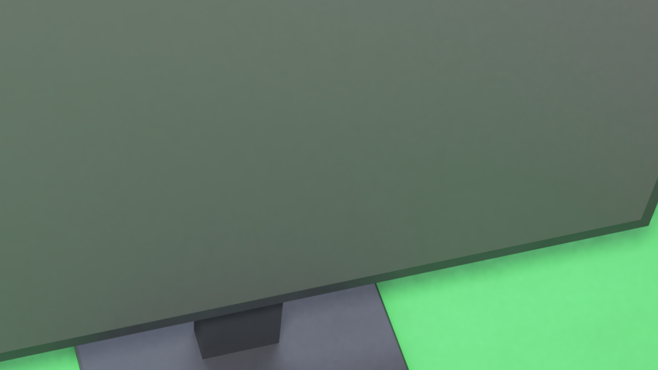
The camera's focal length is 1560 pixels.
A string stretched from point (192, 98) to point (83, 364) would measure 30 cm.
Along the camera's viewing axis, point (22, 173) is 84.2 cm out.
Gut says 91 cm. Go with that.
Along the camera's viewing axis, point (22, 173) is 84.2 cm out.
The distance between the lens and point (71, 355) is 107.9 cm.
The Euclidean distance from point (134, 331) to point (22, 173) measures 19.3 cm.
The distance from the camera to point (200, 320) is 104.6 cm.
